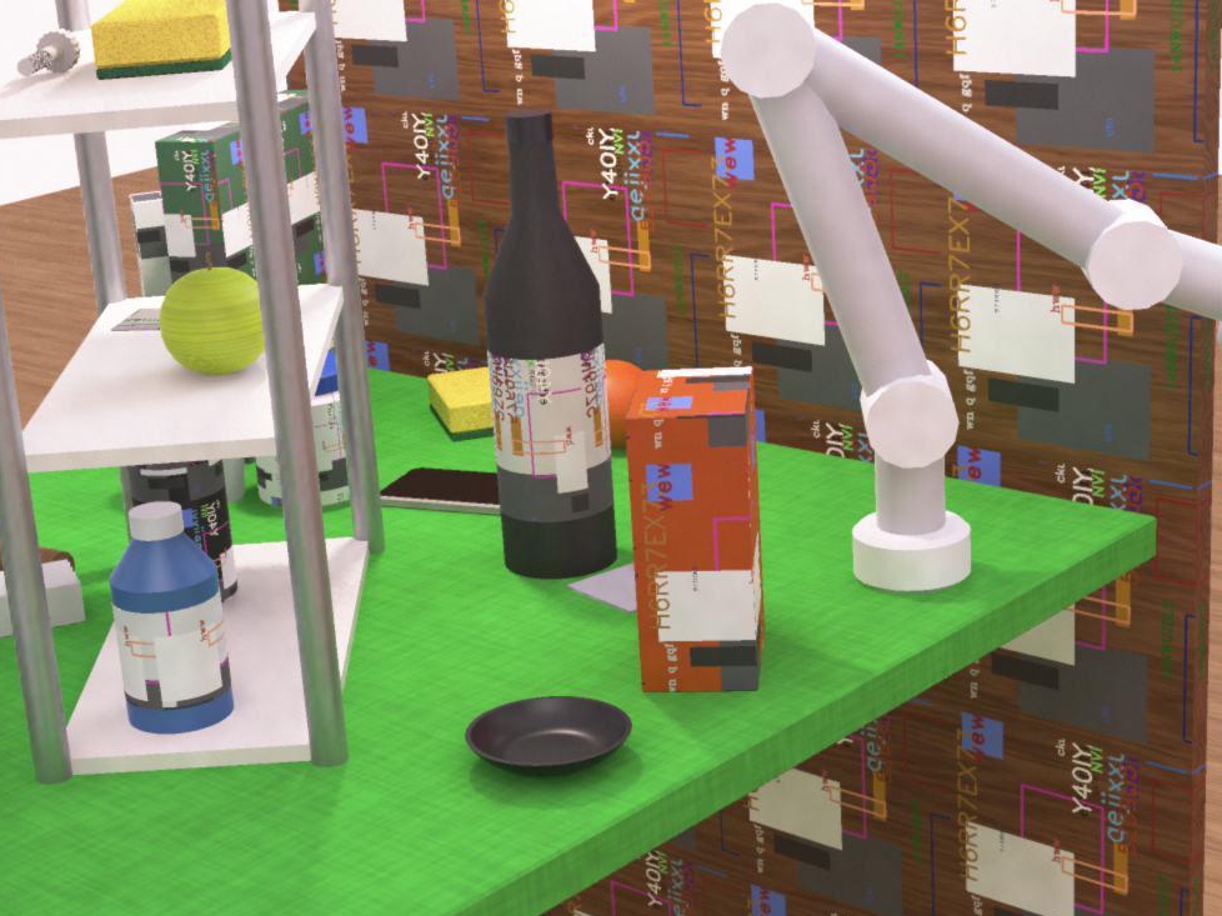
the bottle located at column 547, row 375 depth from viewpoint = 155 centimetres
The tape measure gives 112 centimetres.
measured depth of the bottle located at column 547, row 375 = 112 centimetres
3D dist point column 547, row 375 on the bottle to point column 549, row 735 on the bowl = 21 centimetres
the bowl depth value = 98 centimetres
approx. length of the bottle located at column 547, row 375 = 22 centimetres
